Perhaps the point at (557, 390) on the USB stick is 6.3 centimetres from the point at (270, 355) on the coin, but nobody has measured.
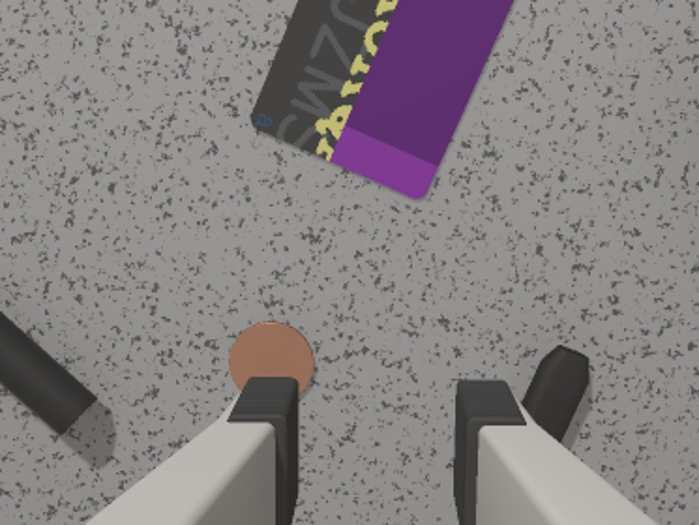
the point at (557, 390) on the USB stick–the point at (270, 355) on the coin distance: 8.3 centimetres
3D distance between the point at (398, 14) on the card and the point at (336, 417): 11.8 centimetres
